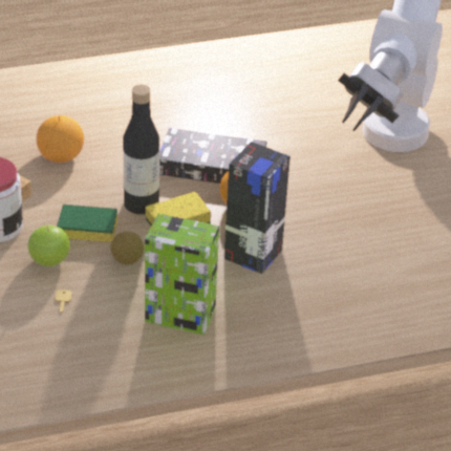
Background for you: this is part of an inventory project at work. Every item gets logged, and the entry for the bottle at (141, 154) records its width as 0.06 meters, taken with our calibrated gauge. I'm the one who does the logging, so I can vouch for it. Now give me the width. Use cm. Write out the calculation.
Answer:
Real span = 6.0 cm (from the question)
So the width is 6.0 cm.
